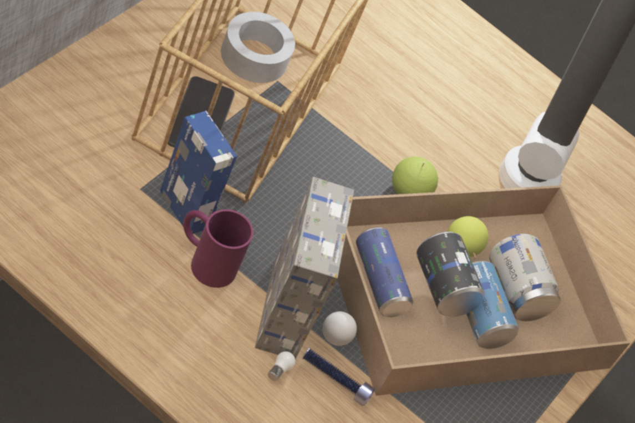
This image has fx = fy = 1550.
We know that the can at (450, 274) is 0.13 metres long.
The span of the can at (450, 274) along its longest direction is 0.13 metres.
